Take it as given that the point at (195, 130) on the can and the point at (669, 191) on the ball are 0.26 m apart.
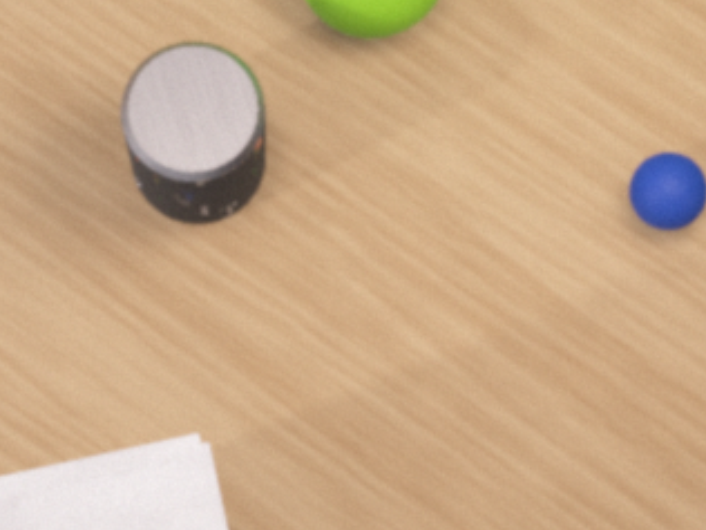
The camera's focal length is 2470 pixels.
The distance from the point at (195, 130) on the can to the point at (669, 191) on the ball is 0.26 m.
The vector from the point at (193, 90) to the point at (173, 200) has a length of 0.07 m.
